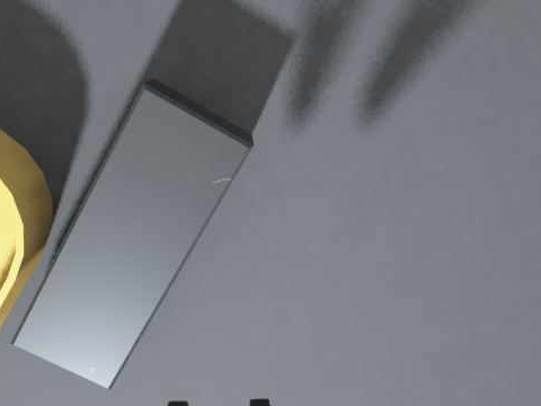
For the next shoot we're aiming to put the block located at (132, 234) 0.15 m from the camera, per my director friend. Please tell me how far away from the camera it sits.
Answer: 0.16 m
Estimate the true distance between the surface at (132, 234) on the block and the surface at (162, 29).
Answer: 0.06 m
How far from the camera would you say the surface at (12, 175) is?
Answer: 0.15 m
